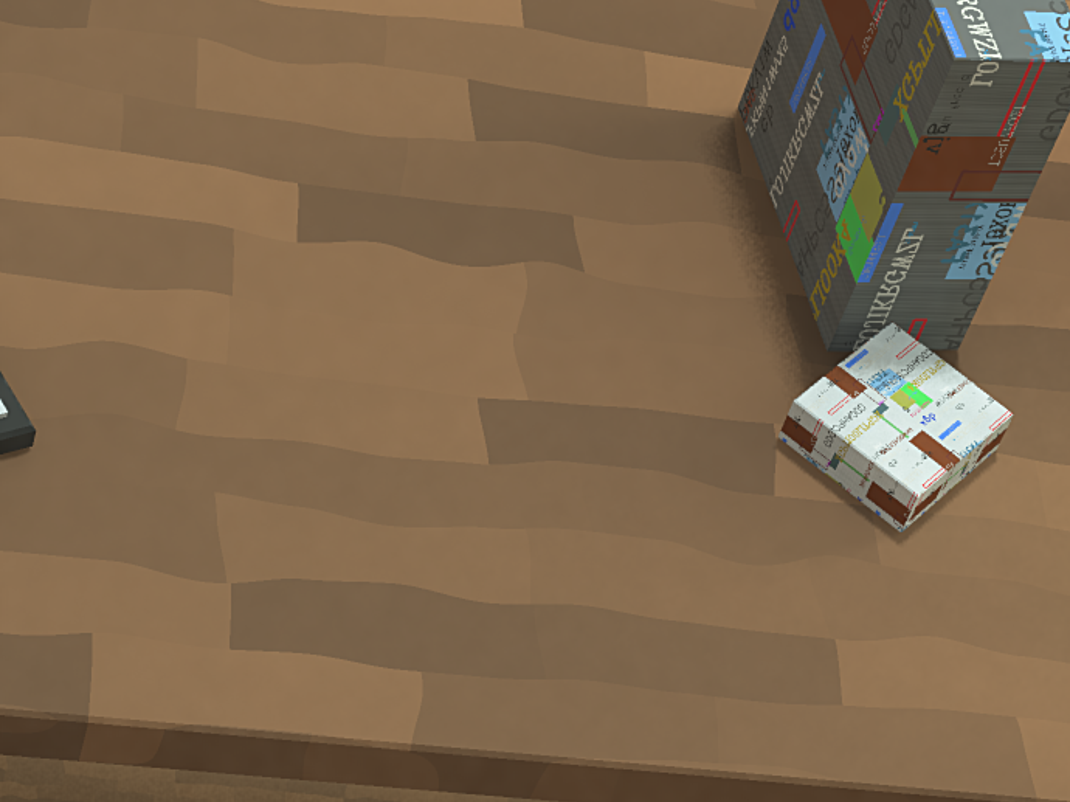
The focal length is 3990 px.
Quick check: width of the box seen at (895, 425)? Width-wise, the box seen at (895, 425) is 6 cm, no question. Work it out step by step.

Physical span = 6.0 cm (from the question)
So the width is 6.0 cm.
